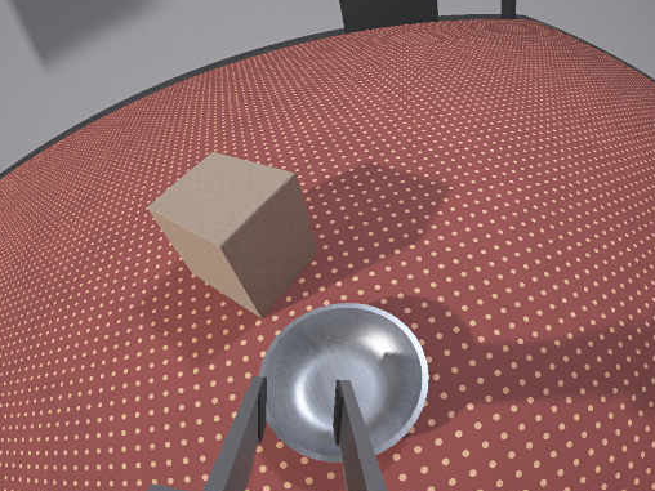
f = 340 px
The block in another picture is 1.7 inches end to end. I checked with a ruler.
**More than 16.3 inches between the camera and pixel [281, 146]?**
No

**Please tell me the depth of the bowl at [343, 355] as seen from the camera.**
7.3 inches

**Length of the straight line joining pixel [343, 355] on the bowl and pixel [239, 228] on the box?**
3.6 inches

